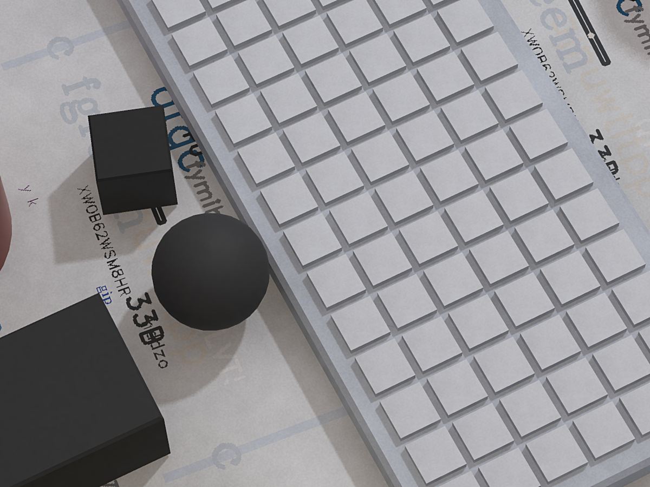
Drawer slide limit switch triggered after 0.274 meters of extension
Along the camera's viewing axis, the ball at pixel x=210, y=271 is 0.845 meters out.
